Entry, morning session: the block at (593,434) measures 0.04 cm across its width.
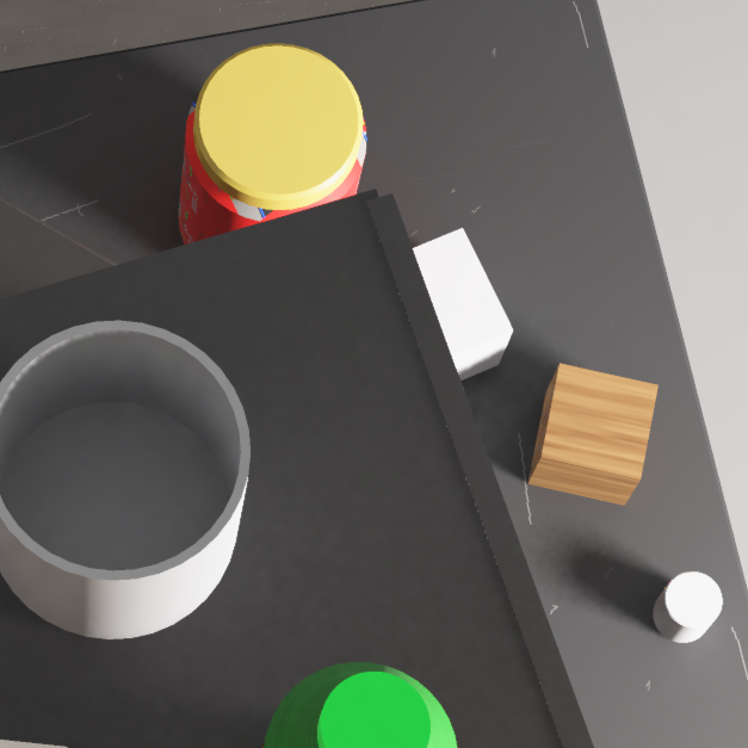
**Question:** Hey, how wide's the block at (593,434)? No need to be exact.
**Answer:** Roughly 0.04 m. The 0.04 cm figure must have the wrong number or unit.

